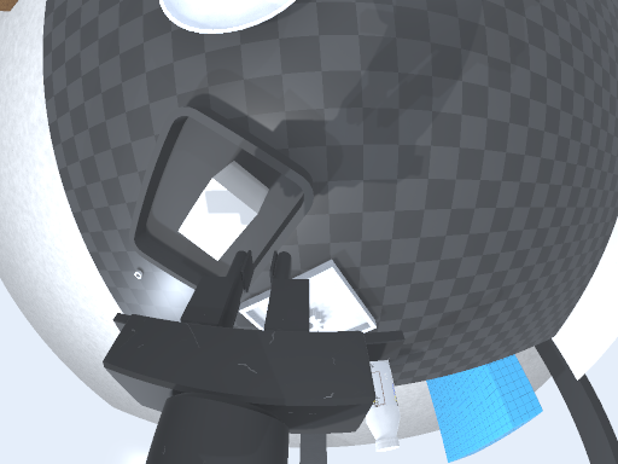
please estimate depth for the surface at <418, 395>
193 centimetres.
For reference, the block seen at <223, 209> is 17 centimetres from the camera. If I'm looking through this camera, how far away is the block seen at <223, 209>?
17 centimetres.
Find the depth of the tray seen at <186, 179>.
21 centimetres.
